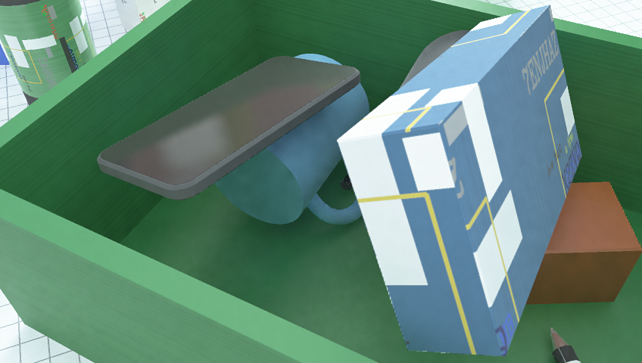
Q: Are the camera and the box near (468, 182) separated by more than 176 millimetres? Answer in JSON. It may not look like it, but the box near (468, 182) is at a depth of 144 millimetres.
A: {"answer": false}
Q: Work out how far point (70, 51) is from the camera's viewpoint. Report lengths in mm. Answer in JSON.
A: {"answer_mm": 310}
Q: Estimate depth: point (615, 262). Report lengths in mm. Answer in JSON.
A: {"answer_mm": 238}
